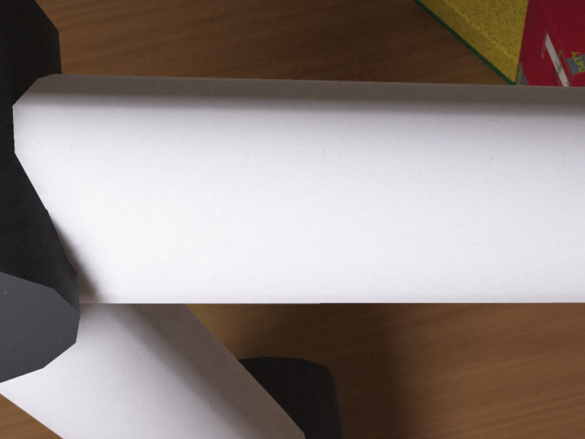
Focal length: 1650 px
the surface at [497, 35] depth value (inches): 45.8
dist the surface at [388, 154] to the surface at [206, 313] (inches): 22.1
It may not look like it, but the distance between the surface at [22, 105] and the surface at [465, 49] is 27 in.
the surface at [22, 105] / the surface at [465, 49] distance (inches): 27
